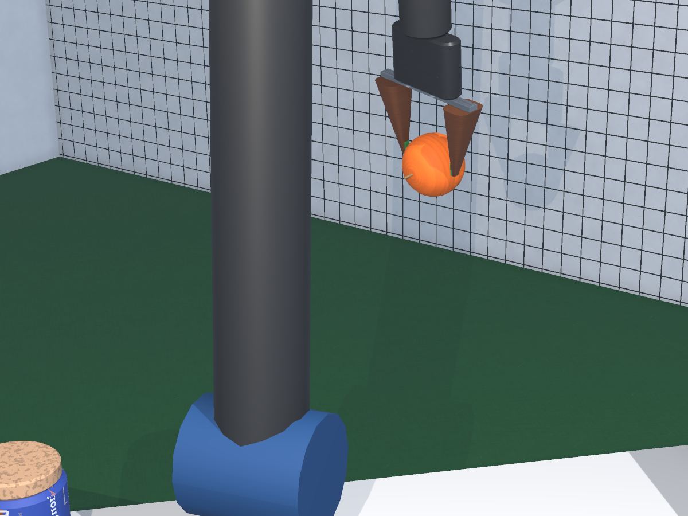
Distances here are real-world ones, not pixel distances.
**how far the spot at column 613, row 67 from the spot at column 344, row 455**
Approx. 2463 mm

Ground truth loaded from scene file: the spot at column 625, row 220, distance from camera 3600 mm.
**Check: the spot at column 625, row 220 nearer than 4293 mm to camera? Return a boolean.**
True

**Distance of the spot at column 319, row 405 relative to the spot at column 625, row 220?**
Approx. 995 mm

